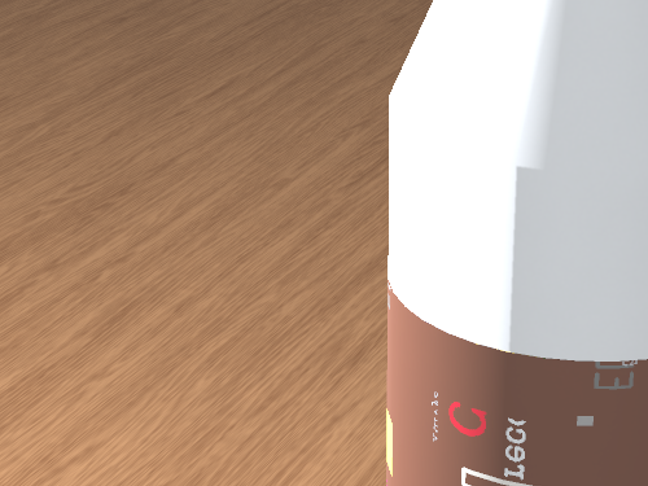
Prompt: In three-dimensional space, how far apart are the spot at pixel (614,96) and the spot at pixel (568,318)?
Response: Roughly 0.04 metres in a straight line.

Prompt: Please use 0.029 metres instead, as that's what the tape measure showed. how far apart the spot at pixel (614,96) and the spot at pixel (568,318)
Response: That's given as 0.029 metres.

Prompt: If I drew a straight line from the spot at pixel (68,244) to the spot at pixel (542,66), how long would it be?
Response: 1.847 metres

